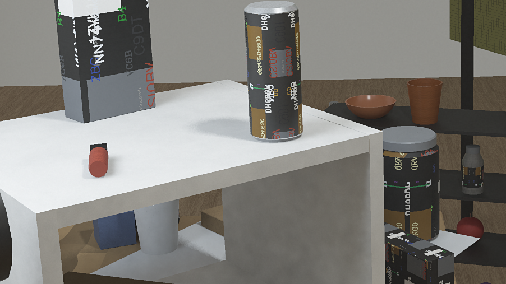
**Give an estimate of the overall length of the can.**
13.8 cm

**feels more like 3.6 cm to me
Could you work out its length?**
13.8 cm

